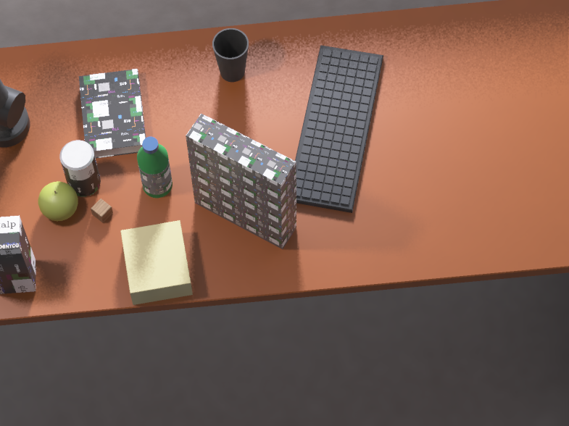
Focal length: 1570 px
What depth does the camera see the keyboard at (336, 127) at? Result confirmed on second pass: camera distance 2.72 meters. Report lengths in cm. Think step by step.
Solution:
Distance ≈ 272.0 cm, as given
So the depth is 272.0 cm.
